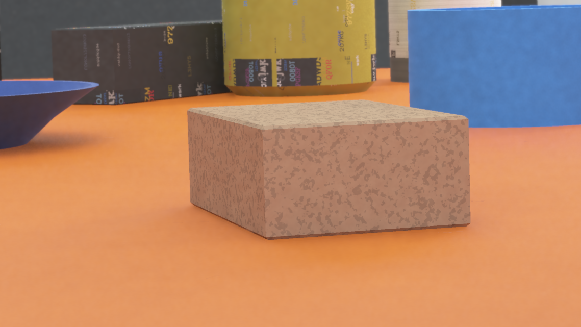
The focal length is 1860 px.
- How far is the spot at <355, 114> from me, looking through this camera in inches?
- The spot at <355, 114> sits about 18.4 inches away.
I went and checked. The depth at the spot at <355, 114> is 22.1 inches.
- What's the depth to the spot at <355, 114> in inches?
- It's 22.1 inches away.
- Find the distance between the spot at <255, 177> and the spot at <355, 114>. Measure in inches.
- It comes to 1.7 inches.
